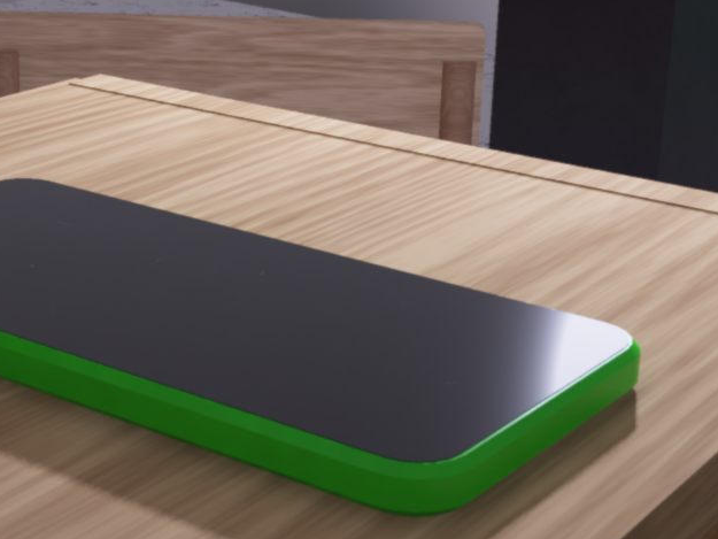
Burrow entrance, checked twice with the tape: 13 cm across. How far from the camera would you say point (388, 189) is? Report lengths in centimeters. 39 cm
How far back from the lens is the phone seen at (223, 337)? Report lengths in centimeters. 28 cm
